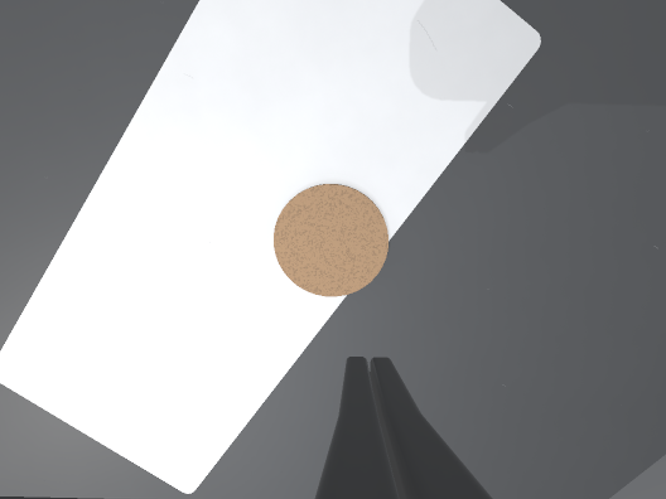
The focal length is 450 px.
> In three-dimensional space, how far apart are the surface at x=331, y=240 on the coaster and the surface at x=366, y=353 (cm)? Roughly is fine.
11 cm.
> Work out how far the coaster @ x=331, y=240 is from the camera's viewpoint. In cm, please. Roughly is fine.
38 cm.
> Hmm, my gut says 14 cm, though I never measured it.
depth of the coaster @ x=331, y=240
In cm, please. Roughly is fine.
38 cm.
